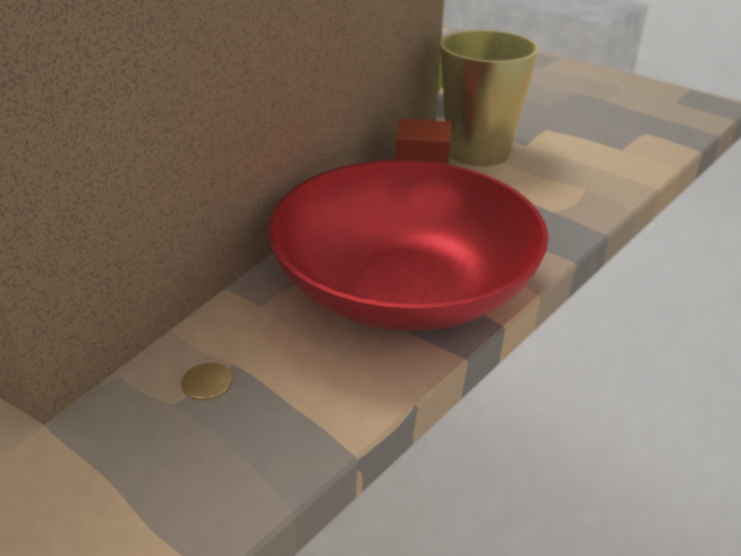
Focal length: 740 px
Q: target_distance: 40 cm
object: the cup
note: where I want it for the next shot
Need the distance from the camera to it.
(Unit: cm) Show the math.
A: Physical span ≈ 6.1 cm
Opposite edges: (443, 98), (525, 98)
Span in the image = 525 − 443 = 82 px
Distance from the camera = focal length × physical span ÷ span in the image = 740 × 6.1 ÷ 82 = 55.0 cm
